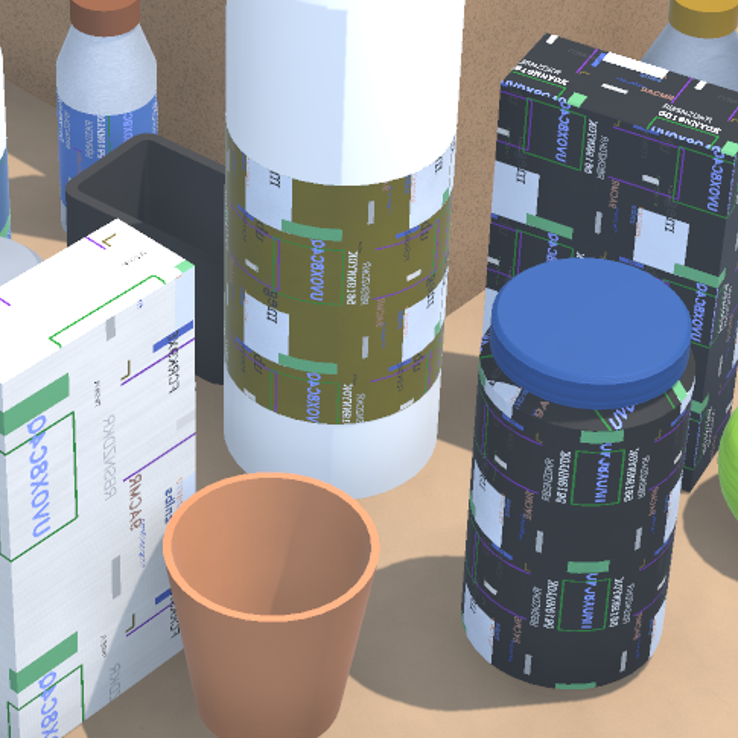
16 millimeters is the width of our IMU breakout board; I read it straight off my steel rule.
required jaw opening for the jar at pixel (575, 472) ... 74 millimeters
